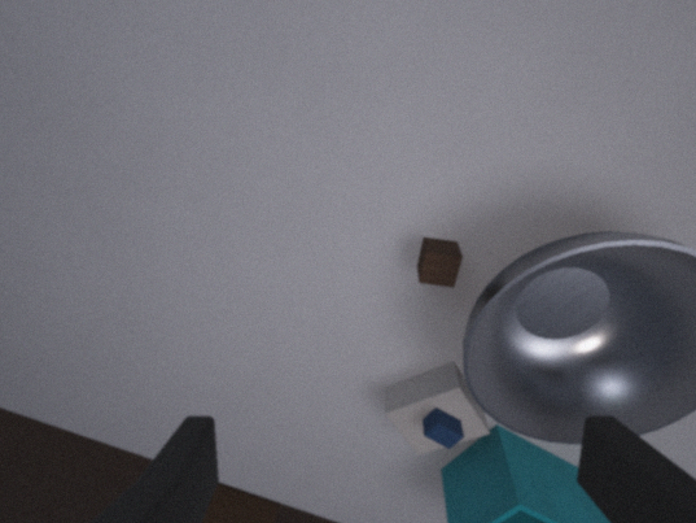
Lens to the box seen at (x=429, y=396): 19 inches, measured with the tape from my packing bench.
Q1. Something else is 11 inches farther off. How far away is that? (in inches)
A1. 30 inches

